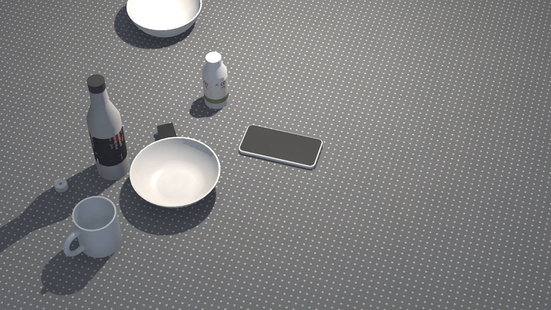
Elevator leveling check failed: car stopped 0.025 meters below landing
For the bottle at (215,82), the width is 0.05 meters.
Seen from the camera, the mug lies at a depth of 1.73 meters.
